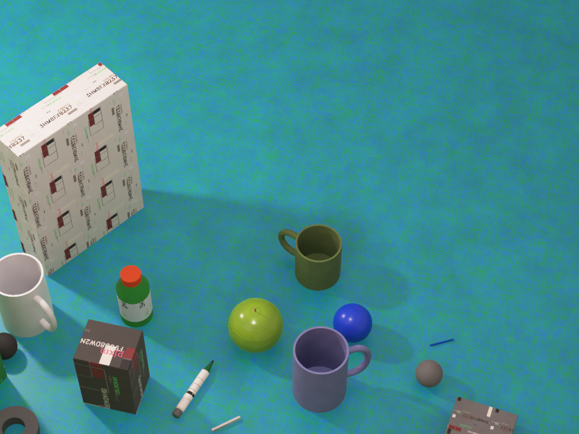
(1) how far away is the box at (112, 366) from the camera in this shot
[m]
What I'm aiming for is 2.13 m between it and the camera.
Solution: 1.84
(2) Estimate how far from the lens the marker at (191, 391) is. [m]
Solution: 1.94
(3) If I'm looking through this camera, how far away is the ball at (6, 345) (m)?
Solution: 1.96
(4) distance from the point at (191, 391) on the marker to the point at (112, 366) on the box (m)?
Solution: 0.15
